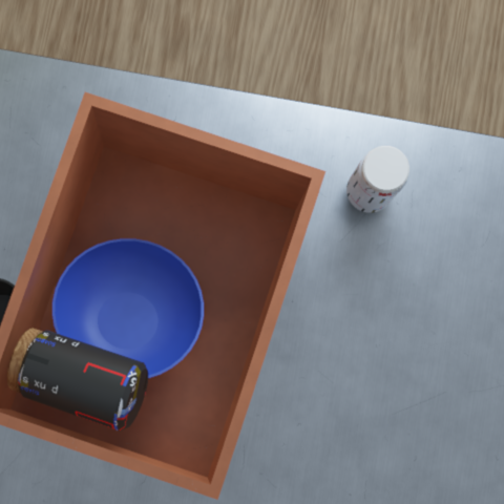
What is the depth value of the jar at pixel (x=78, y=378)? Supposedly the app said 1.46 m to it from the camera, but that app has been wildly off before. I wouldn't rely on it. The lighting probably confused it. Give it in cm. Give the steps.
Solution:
Actual span: about 8.1 cm
Edges: (65, 411), (88, 345)
Apparent span = sqrt((88 - 65)^2 + (411 - 345)^2) = 70 px
Focal length: about 1240 px
Distance = focal length * actual span / apparent span = 1240 * 8.1 / 70 = 143.5 cm
